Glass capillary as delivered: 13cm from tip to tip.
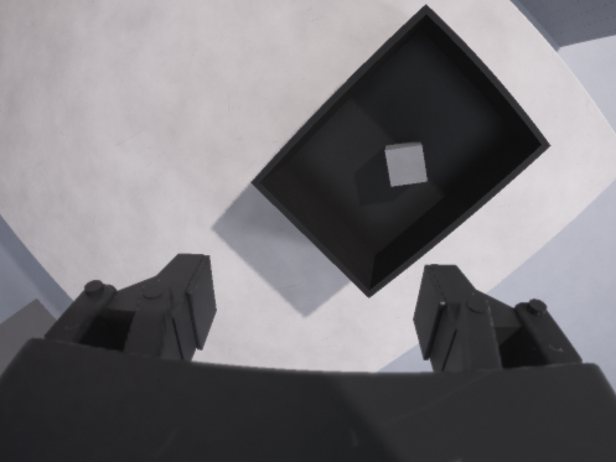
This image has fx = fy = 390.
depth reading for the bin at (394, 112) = 35.1cm.
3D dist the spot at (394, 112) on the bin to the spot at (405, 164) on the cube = 5.6cm.
